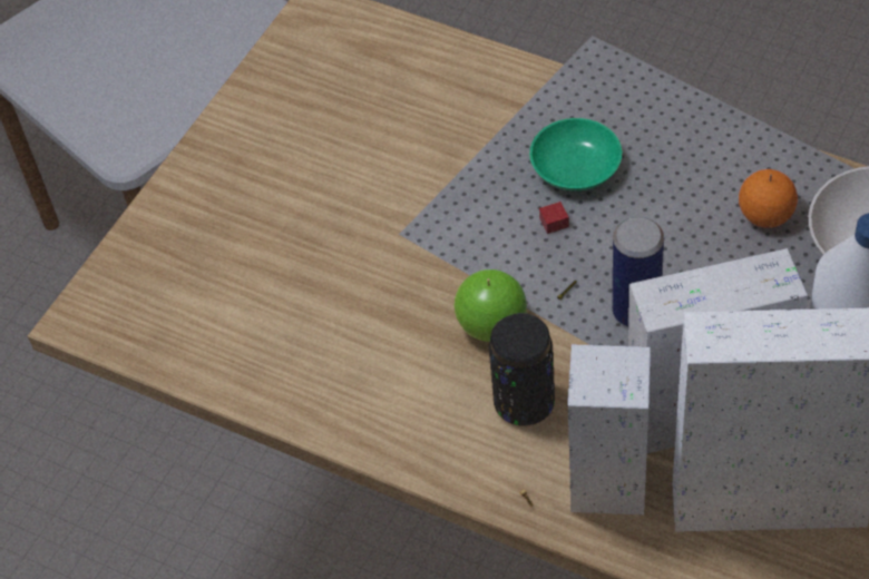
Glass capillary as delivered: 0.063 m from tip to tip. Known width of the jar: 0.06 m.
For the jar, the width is 0.06 m.
